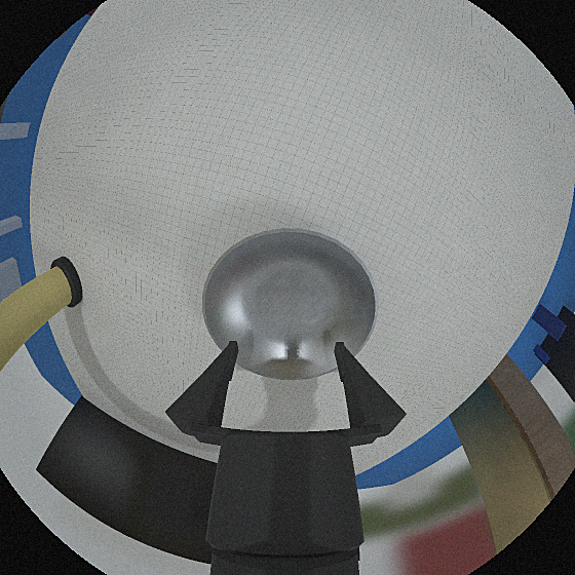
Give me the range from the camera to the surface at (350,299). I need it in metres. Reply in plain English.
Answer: The depth is 0.207 meters.
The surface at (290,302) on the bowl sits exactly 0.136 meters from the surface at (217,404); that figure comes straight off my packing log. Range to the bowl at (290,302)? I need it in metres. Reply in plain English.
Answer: The depth is 0.222 meters.
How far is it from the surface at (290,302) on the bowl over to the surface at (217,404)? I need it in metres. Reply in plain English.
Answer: Based on your figure, 0.136 meters.
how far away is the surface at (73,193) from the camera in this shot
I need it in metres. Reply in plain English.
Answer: 0.167 meters.
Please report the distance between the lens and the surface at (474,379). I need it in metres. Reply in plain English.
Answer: The camera is 0.299 meters from the surface at (474,379).
